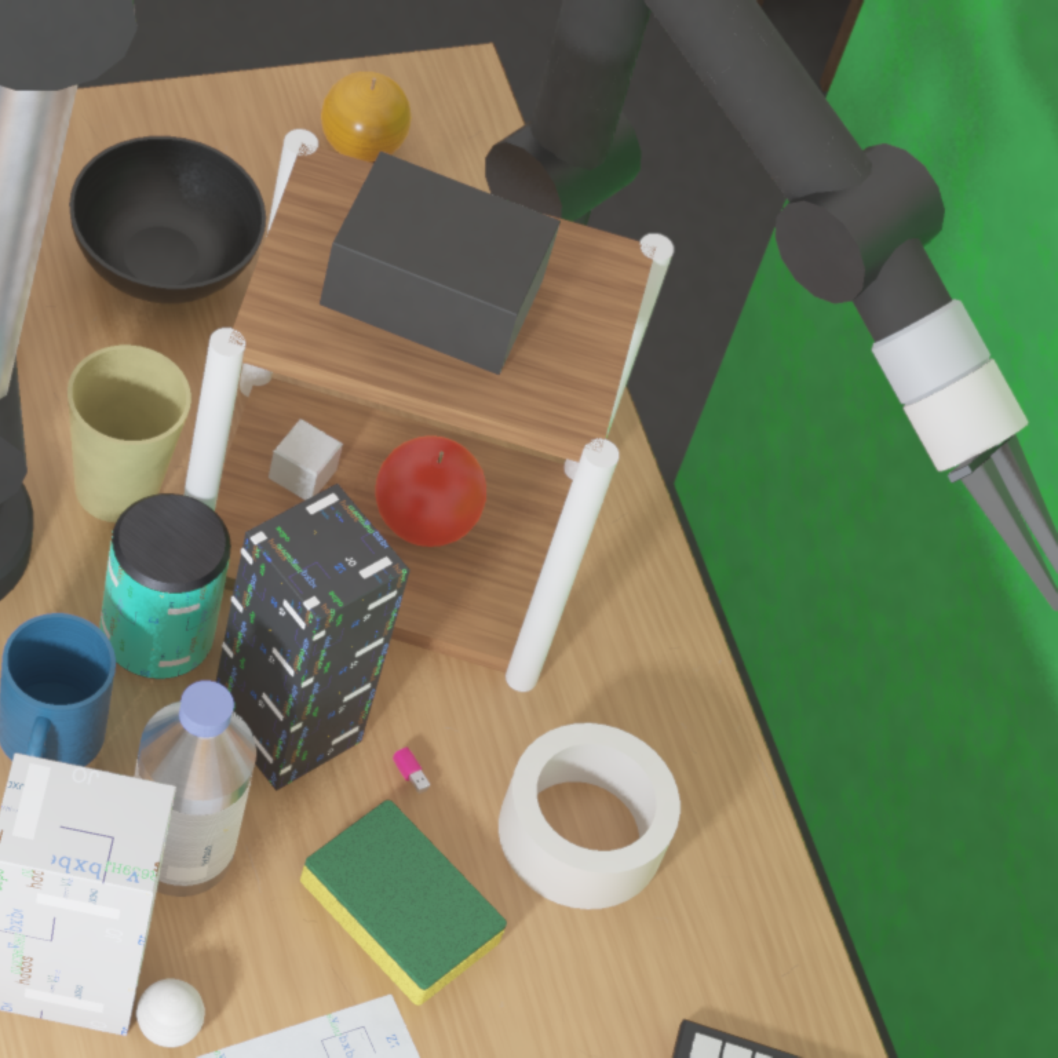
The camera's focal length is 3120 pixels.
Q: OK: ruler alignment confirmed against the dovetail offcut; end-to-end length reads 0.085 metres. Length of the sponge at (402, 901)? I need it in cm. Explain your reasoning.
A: Distance from the camera ≈ 190.0 cm
Endpoints: (341, 834), (466, 969)
Size in the image = √((466 - 341)² + (969 - 834)²) = 184 px
True size = distance from the camera · size in the image / focal length = 190.0 · 184 / 3120 = 11.2 cm
